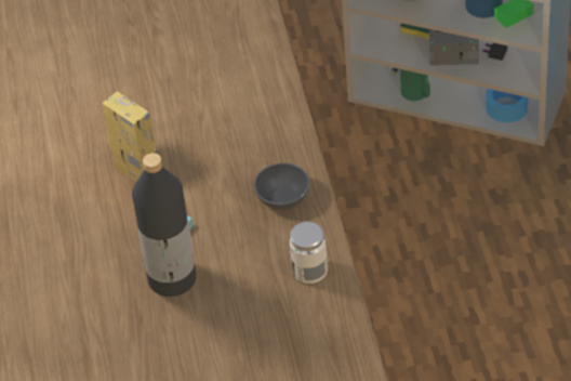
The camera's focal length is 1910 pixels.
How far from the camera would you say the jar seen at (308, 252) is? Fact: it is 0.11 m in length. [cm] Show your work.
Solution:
Physical size ≈ 11.0 cm, as given
Edge pixels: (305, 222), (311, 282)
Apparent size = √((311 - 305)² + (282 - 222)²) = 60 px
Depth = focal length · physical size / apparent size = 1910 · 11.0 / 60 = 350.2 cm
